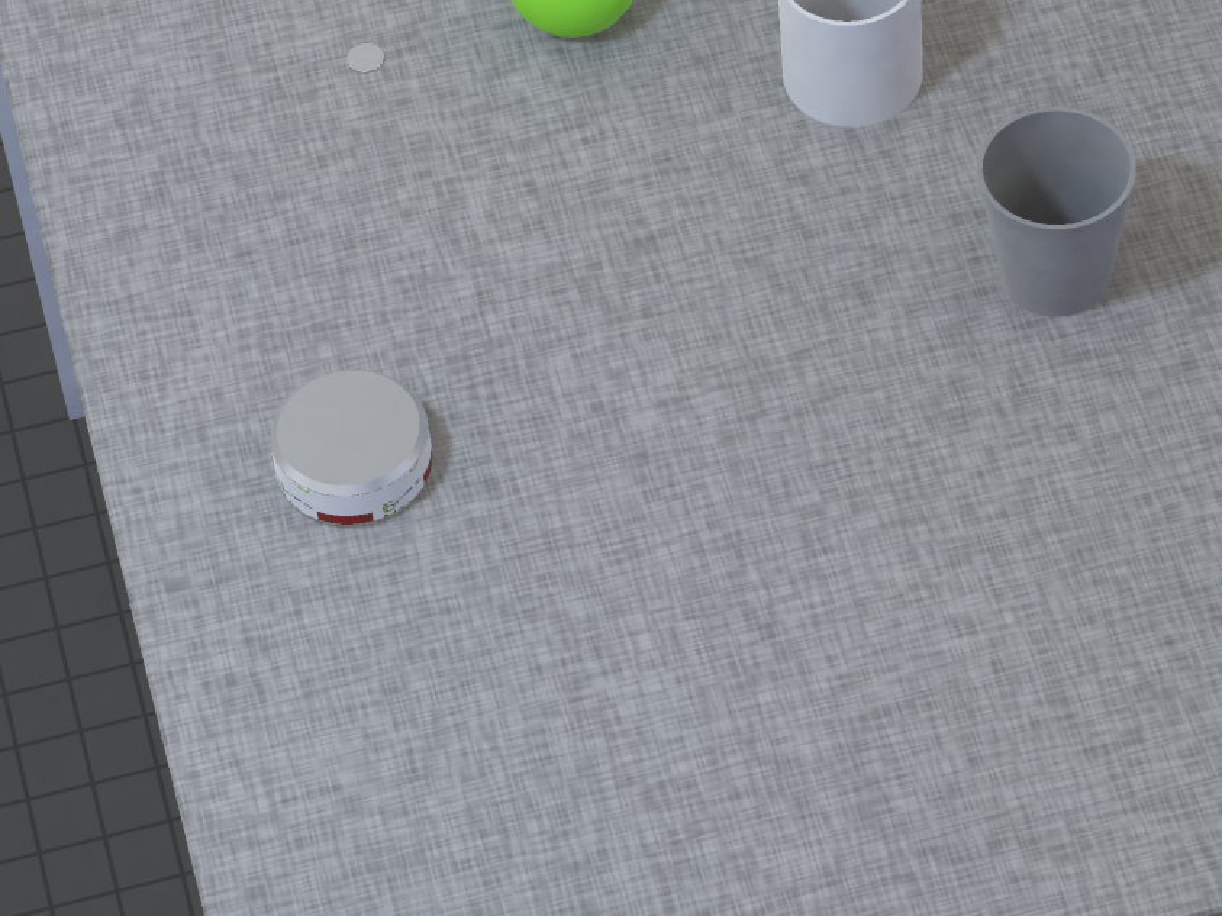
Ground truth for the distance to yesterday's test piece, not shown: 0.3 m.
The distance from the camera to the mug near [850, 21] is 3.05 m.
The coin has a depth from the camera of 3.04 m.
